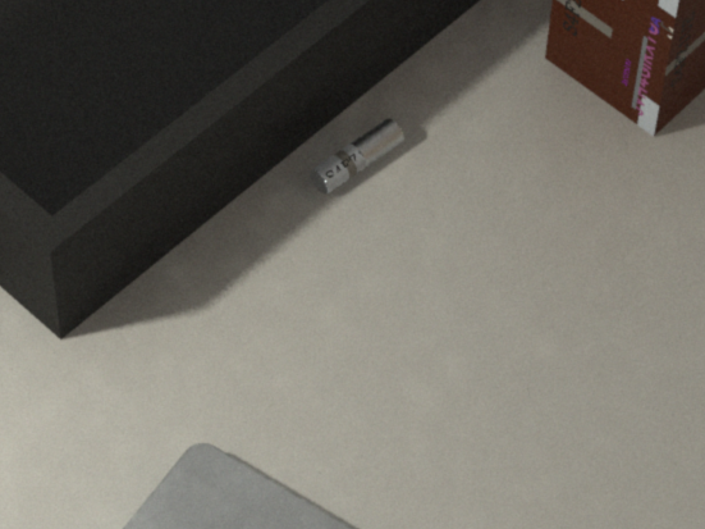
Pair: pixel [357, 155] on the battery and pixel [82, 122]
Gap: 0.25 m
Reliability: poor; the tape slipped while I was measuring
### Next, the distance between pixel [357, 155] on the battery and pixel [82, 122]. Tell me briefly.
Straight-line distance, pixel [357, 155] on the battery to pixel [82, 122]: 0.14 m.

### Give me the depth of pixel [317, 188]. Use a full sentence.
Pixel [317, 188] has a depth from the camera of 1.39 m.

